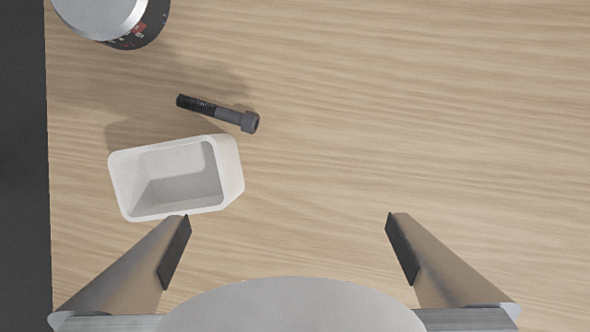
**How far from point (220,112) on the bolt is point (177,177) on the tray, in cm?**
7.7 centimetres.

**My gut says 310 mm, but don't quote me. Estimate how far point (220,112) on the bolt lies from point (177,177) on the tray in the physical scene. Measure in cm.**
7.7 centimetres.

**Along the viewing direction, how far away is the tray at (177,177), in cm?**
24 centimetres.

